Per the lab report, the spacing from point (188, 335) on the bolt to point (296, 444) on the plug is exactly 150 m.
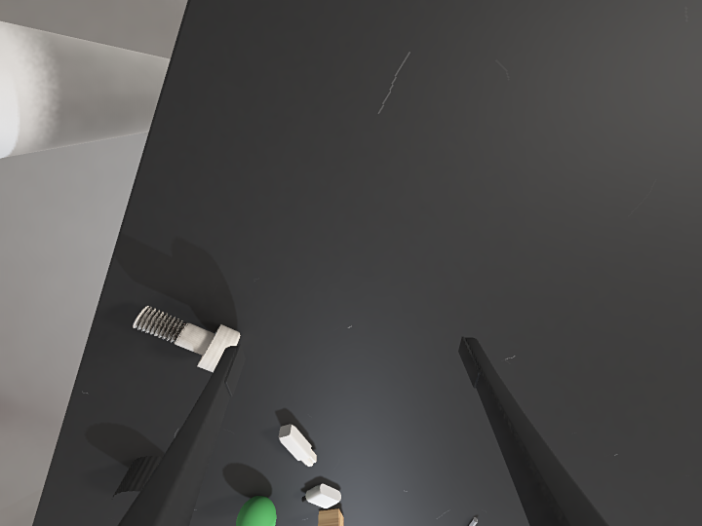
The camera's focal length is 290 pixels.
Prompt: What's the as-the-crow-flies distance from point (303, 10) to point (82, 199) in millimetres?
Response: 1296mm

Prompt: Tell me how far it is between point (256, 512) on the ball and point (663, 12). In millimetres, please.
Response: 487mm

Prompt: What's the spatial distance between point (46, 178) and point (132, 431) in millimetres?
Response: 1181mm

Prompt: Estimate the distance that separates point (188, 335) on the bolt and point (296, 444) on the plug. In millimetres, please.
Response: That 150 m doesn't fit this picture. I'd estimate 154mm.

